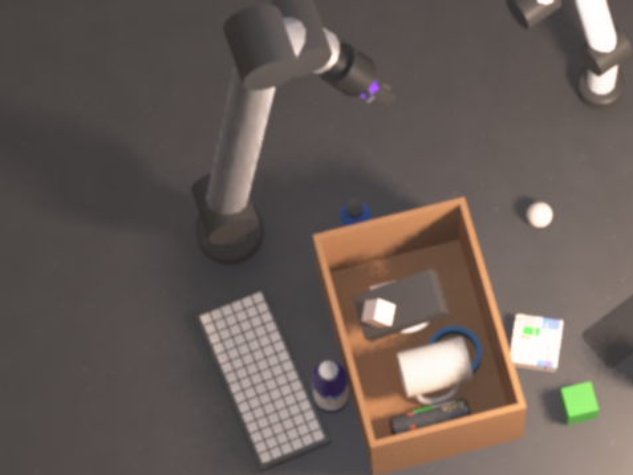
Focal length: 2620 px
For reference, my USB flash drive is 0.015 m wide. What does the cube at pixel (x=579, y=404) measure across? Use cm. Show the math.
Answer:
Distance from the camera ~ 437.3 cm
Opposite edges: (563, 407), (594, 399)
Size in the image = sqrt((594 - 563)**2 + (407 - 399)**2) = 32 px
True size = distance from the camera * size in the image / focal length = 437.3 * 32 / 2620 = 5.3 cm
